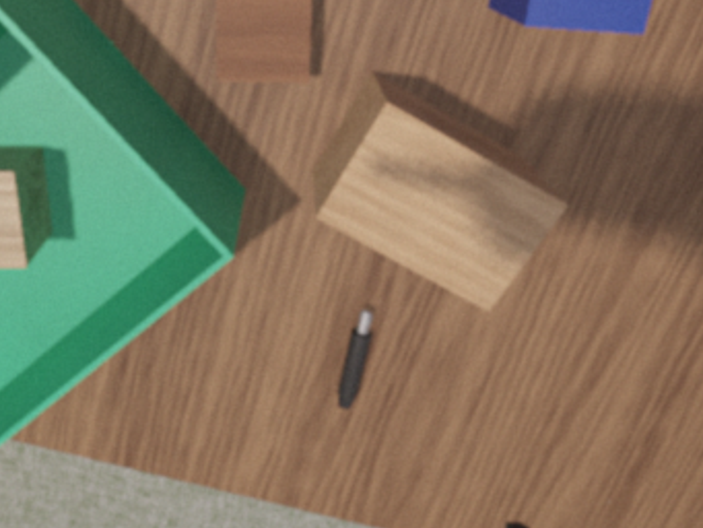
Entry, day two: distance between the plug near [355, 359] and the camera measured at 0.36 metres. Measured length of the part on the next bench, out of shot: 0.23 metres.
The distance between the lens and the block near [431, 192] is 0.282 metres.
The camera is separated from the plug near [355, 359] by 0.36 metres.
